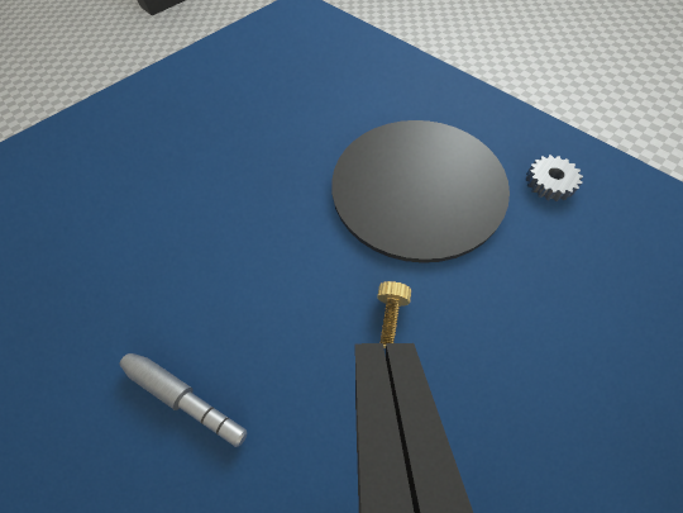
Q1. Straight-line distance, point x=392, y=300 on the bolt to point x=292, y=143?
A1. The distance from point x=392, y=300 on the bolt to point x=292, y=143 is 11.9 centimeters.

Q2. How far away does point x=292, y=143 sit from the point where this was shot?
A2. The camera sees point x=292, y=143 at a depth of 20.1 centimeters.

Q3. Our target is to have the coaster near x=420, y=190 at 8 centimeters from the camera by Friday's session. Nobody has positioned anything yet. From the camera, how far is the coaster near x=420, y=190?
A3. Along the camera's viewing axis, the coaster near x=420, y=190 is 17.2 centimeters out.

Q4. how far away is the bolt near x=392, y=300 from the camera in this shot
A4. The bolt near x=392, y=300 has a depth from the camera of 14 centimeters.

